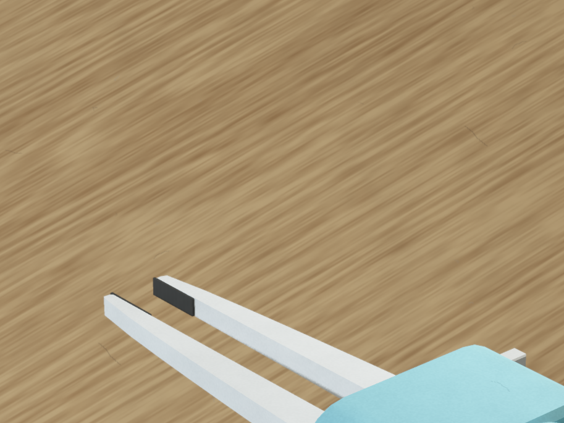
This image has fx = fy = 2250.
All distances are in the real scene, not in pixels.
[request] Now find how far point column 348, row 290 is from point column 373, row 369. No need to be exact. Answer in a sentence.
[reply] They're about 1.16 metres apart.
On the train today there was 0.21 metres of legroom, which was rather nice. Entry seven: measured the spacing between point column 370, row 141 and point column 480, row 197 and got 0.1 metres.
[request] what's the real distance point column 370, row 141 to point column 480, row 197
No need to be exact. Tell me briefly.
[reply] Straight line: 0.1 metres.
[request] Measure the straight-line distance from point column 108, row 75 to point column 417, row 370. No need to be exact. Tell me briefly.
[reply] Straight line: 1.24 metres.
